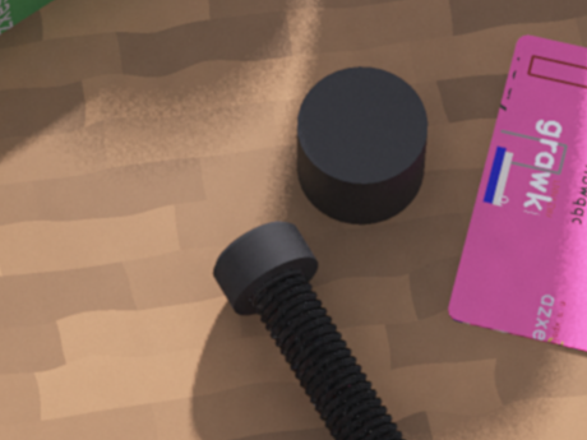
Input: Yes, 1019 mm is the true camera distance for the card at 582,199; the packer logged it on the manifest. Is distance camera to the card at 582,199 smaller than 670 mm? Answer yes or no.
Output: No
